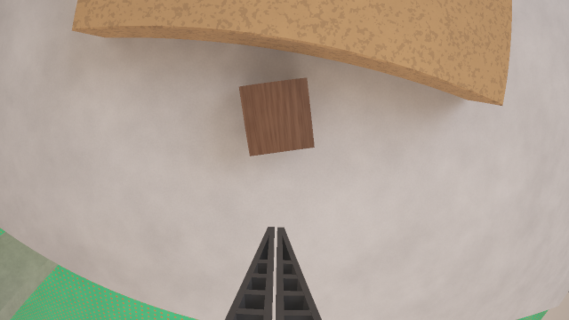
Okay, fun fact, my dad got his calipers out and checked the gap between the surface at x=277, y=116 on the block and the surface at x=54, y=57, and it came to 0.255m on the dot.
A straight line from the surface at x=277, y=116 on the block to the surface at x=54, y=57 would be 0.255m long.
